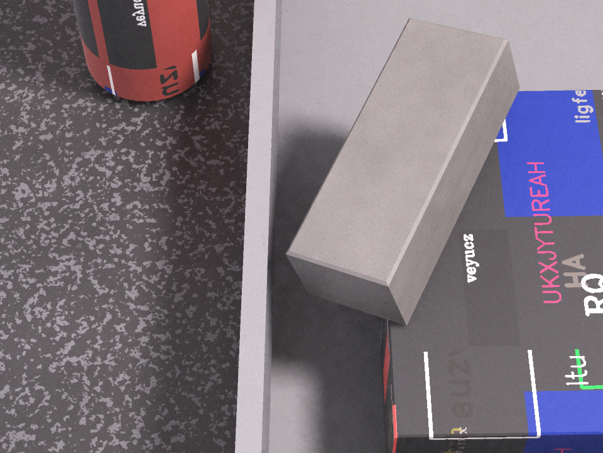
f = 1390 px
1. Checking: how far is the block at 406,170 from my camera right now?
55.8 cm
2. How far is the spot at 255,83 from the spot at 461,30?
9.4 cm
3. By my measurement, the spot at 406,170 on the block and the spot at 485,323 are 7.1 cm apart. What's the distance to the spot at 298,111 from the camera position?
69.9 cm
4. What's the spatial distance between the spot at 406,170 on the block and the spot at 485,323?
7.1 cm
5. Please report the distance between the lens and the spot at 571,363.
55.8 cm
